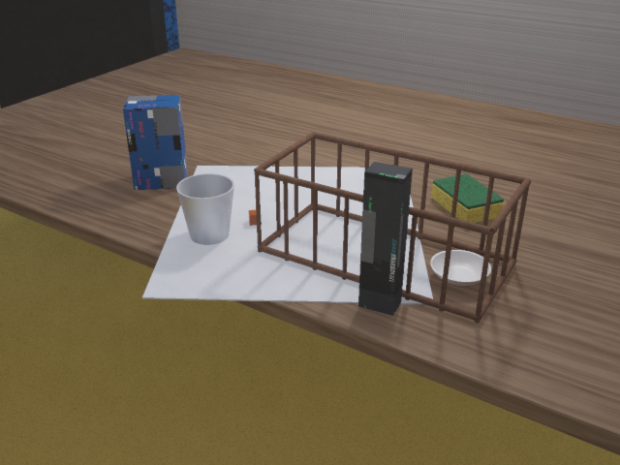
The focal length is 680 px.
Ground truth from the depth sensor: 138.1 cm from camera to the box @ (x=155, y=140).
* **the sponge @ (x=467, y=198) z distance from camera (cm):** 131.1
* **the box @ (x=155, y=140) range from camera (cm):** 138.1
